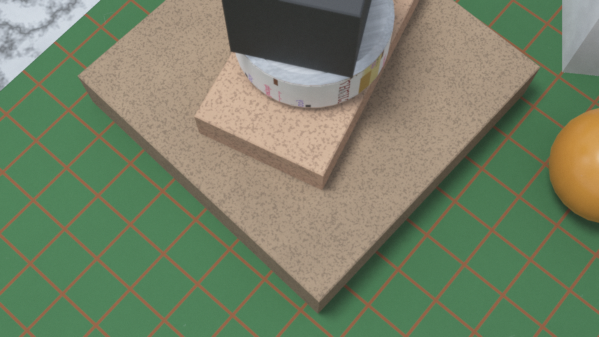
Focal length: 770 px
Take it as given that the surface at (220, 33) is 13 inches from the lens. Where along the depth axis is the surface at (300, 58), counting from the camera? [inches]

10.6

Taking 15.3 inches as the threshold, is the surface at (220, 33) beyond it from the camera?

no

